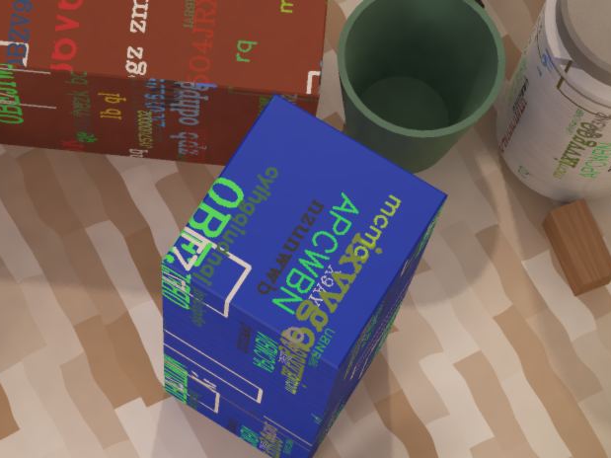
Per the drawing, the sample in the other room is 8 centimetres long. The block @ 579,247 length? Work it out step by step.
Distance ≈ 82.8 cm
Edges: (561, 206), (597, 287)
Apparent span = √((597 − 561)² + (287 − 206)²) = 89 px
Focal length ≈ 1930 px
Real span = distance × apparent span ÷ focal length = 82.8 × 89 ÷ 1930 = 3.8 cm
